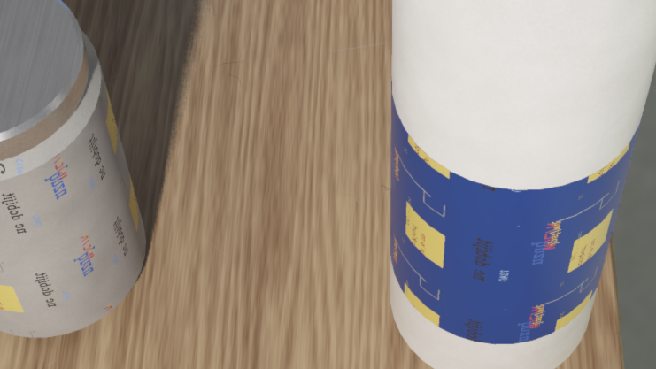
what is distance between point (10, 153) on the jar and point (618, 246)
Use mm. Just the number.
1091
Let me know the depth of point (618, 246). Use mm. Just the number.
1510
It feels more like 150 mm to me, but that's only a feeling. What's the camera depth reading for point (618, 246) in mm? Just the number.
1510
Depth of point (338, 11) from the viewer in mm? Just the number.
713
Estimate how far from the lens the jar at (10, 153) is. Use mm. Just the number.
507
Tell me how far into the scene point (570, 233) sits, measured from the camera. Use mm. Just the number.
502
